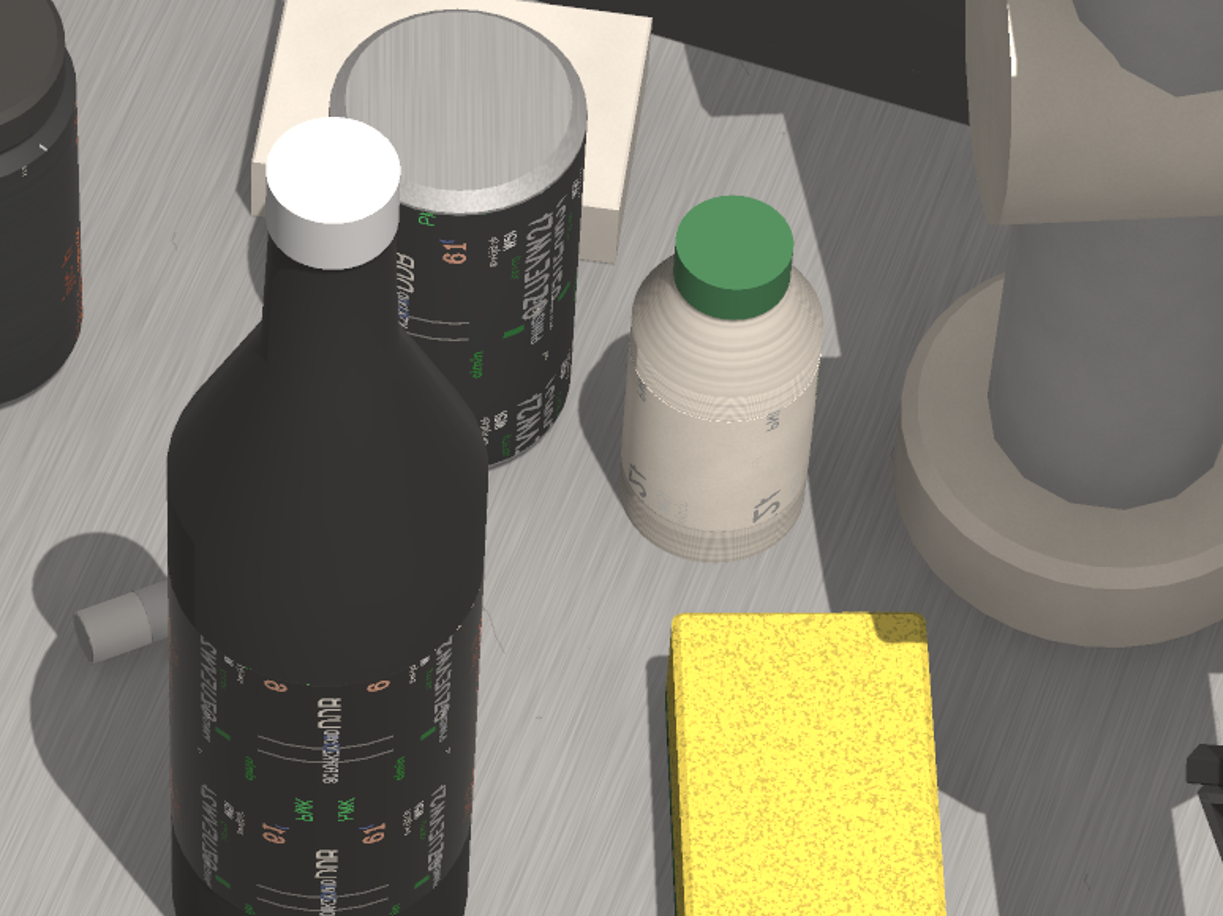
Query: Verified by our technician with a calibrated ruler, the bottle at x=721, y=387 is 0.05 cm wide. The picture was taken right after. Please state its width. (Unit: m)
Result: 0.05 cm can't be right. It looks like about 0.05 meters.
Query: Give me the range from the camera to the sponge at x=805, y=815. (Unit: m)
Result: approx. 1.86 meters
